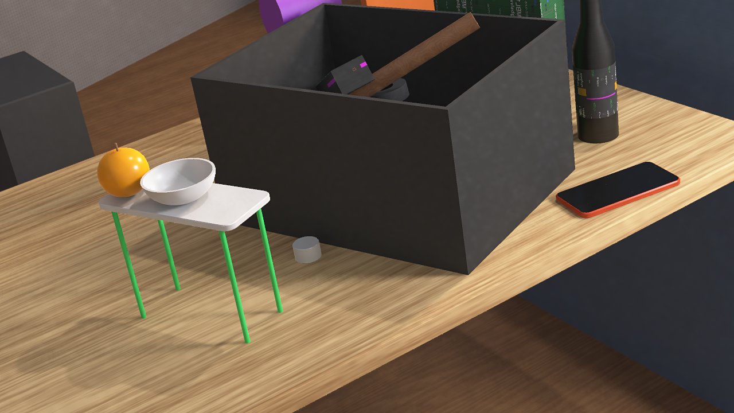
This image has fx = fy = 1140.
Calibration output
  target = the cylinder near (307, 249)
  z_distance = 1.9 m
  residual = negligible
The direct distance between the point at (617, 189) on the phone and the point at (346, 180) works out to 0.48 m.
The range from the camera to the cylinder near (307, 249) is 1.9 m.
